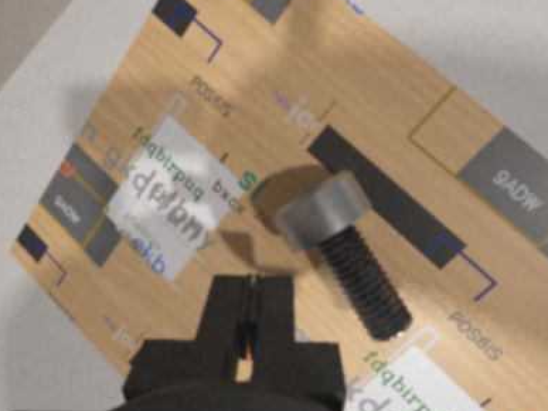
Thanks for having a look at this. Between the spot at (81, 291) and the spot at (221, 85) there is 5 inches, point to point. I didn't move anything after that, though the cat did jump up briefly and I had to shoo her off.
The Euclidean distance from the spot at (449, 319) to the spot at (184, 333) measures 5 inches.
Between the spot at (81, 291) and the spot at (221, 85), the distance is 5 inches.
